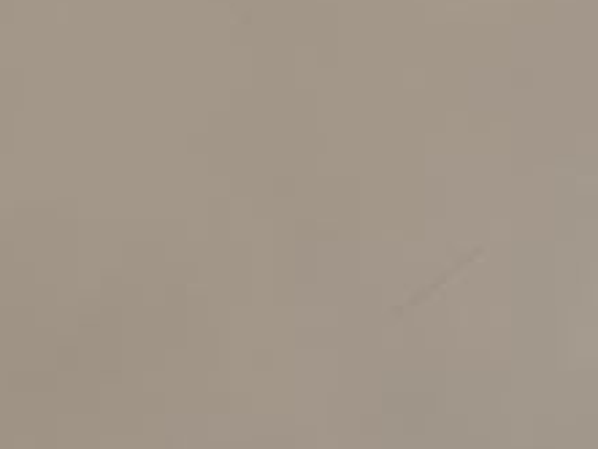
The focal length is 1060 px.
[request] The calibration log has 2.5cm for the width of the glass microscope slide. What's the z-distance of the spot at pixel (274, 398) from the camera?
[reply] about 28.4cm
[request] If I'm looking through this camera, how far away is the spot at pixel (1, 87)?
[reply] about 25.3cm
